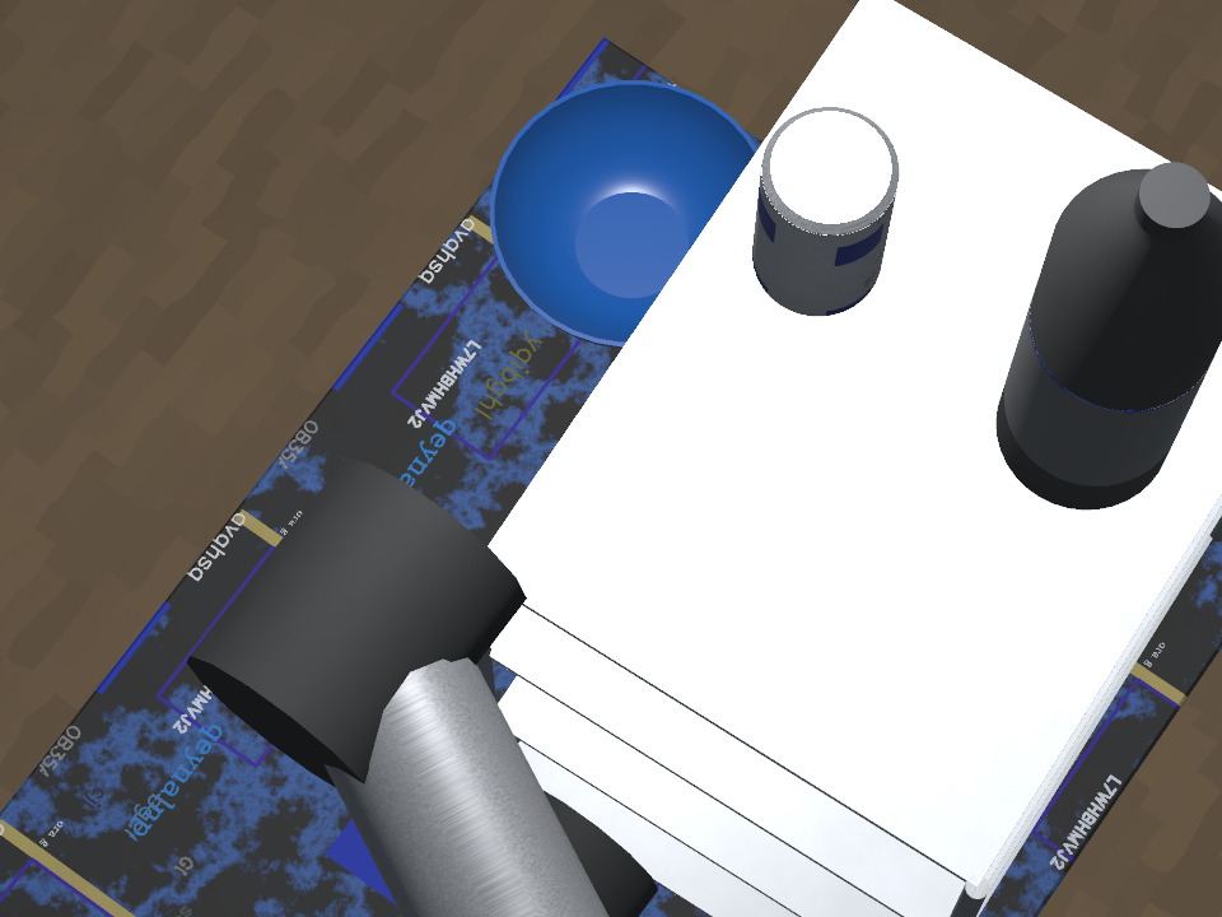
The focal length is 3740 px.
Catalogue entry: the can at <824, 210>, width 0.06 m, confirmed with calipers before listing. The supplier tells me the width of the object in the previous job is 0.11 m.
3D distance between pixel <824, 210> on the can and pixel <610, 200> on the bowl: 0.6 m
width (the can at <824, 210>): 0.06 m
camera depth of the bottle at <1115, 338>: 1.55 m
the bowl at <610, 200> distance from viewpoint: 2.27 m
